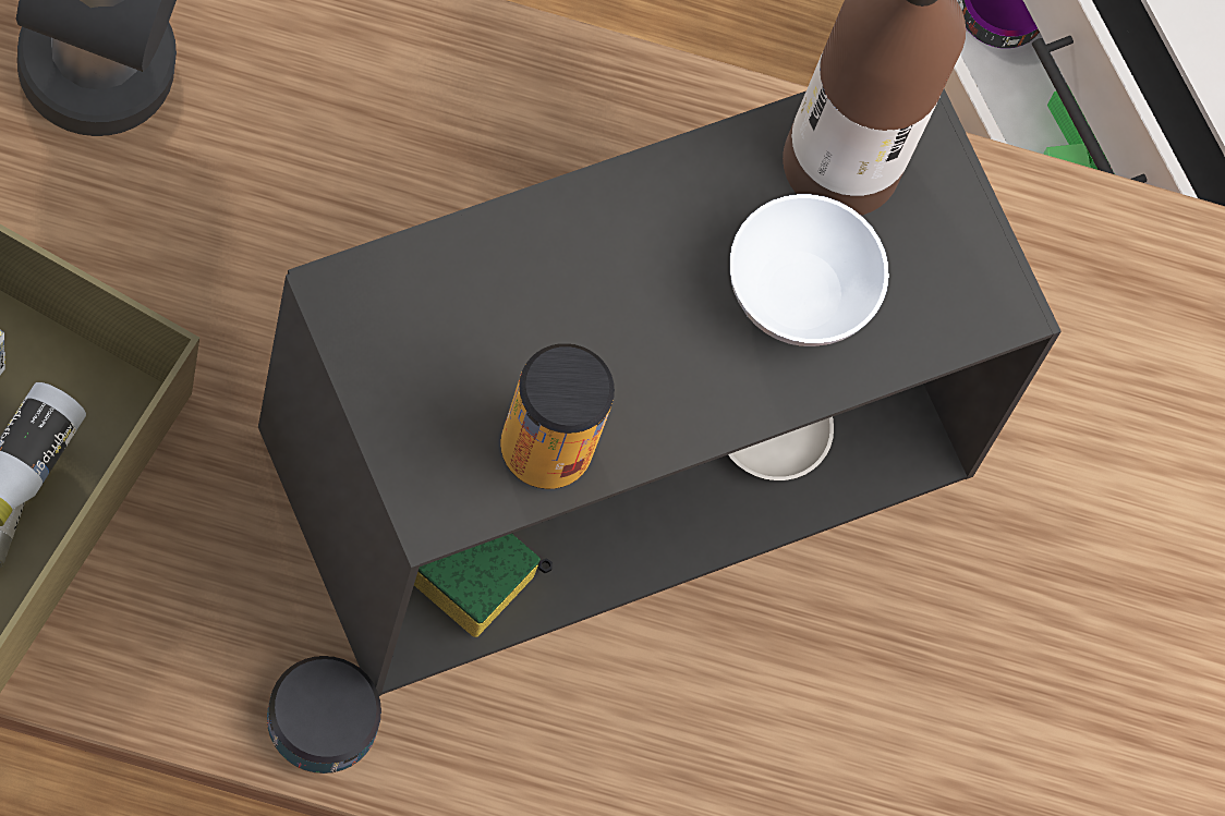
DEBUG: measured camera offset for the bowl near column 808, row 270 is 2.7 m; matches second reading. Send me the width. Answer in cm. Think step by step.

Depth ~ 270.0 cm (from the question)
Edge pixels: (730, 270), (887, 270)
Span in the image = 887 - 730 = 157 px
Focal length ~ 4690 px
Physical span = depth * span in the image / focal length = 270.0 * 157 / 4690 = 9.0 cm
